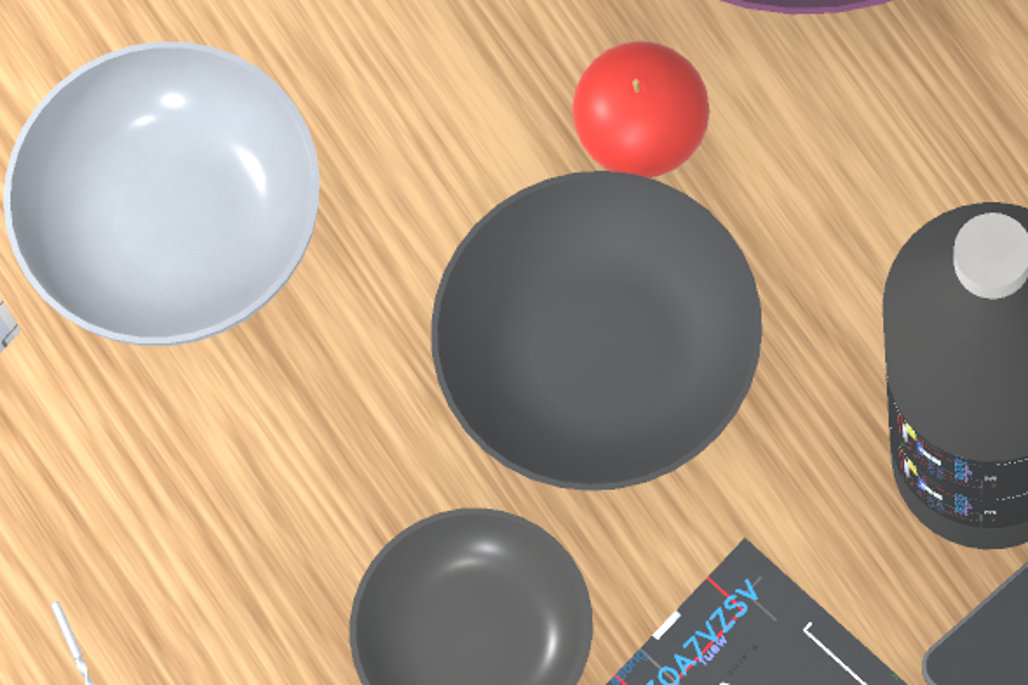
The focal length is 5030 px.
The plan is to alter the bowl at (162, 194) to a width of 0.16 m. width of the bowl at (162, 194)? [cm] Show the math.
Distance ≈ 225.9 cm
Edges: (50, 305), (273, 82)
Size in the image = √((273 − 50)² + (305 − 82)²) = 315 px
Actual size = distance × size in the image ÷ focal length = 225.9 × 315 ÷ 5030 = 14.1 cm
